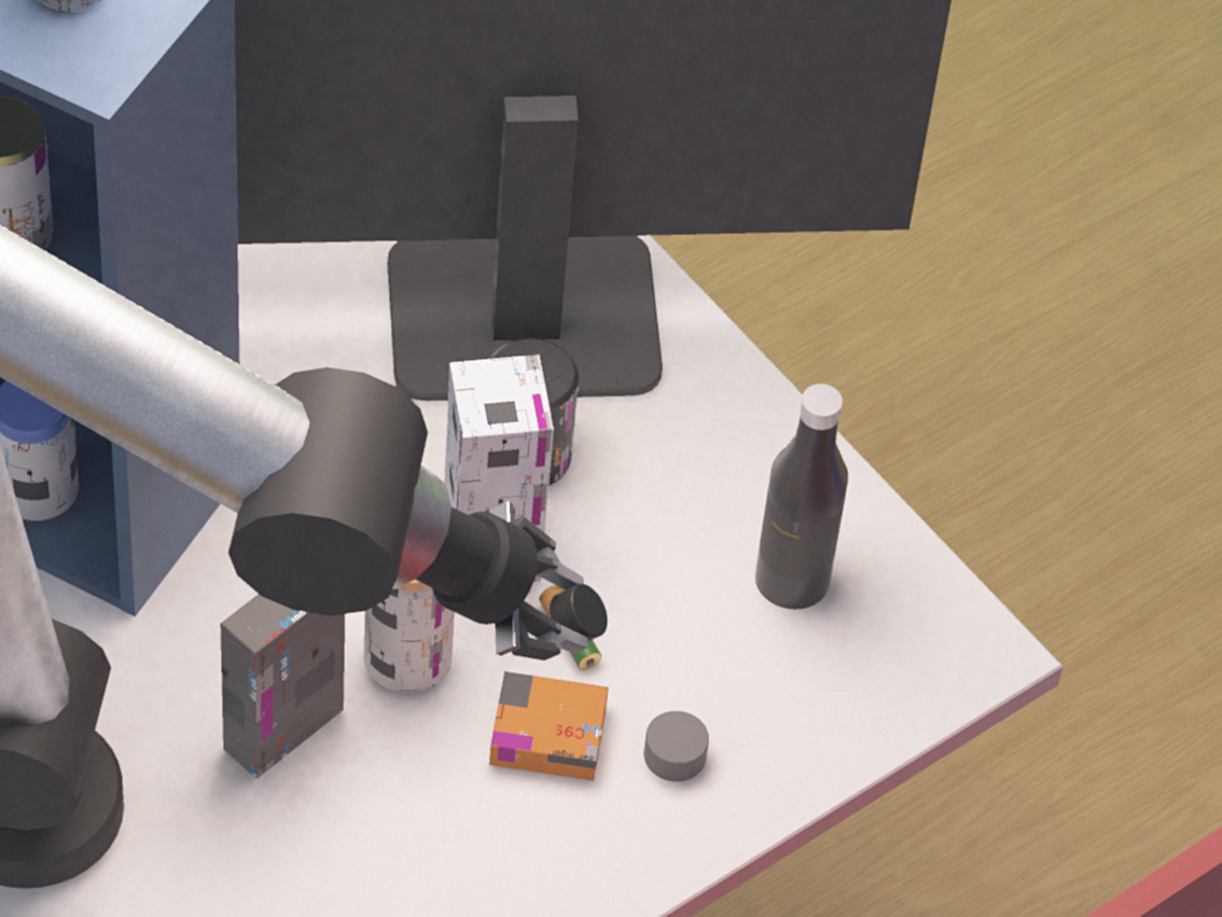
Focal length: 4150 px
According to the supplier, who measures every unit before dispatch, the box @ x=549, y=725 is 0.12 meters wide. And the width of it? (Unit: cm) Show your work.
Physical size = 12.0 cm, as given
So the width is 12.0 cm.
